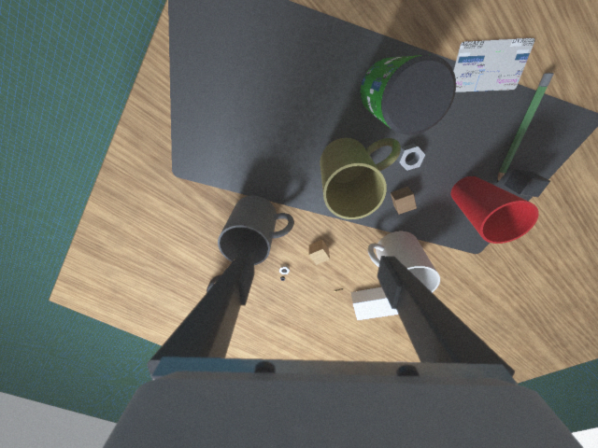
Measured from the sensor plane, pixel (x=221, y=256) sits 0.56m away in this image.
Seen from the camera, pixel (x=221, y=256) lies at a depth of 0.56m.
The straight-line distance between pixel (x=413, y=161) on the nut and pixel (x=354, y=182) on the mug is 0.1m.
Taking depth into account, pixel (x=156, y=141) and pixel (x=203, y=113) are 0.1m apart.
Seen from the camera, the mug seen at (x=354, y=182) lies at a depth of 0.43m.
